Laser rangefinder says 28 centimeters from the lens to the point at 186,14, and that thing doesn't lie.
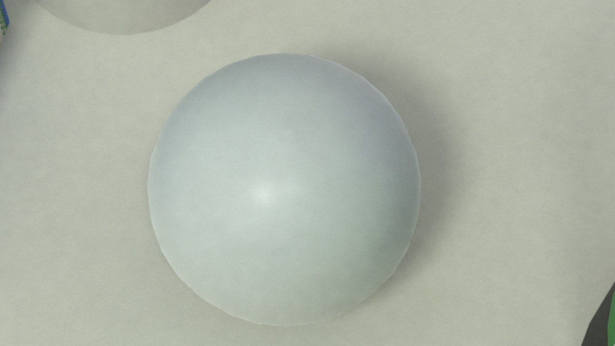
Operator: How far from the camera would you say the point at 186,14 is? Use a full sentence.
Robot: Measured from the camera, the point at 186,14 is 28 centimeters away.
